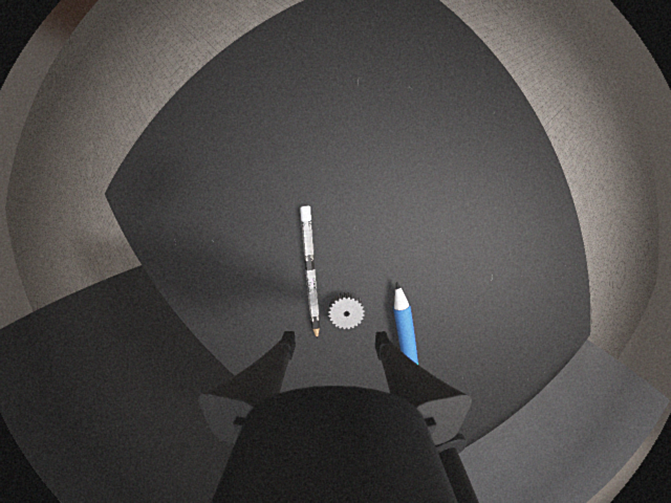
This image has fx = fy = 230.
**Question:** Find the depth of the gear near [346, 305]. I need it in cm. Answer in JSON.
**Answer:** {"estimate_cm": 22.7}

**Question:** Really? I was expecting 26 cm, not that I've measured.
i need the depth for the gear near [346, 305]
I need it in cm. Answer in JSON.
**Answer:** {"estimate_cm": 22.7}

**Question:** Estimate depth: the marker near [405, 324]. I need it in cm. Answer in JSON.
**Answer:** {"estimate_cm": 22.8}

